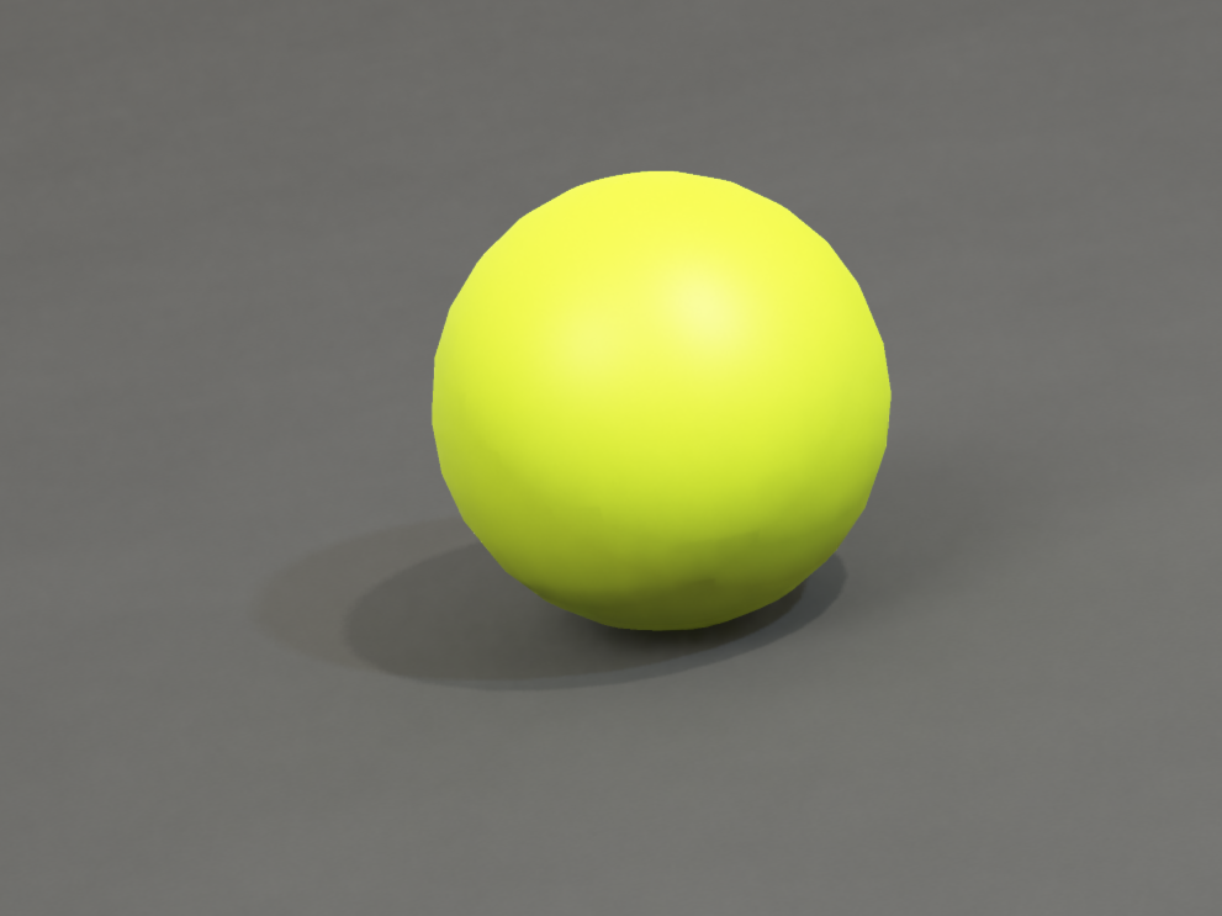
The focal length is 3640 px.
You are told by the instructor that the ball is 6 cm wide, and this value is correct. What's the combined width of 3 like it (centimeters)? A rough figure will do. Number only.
18
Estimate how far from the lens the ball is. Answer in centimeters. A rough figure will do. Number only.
46
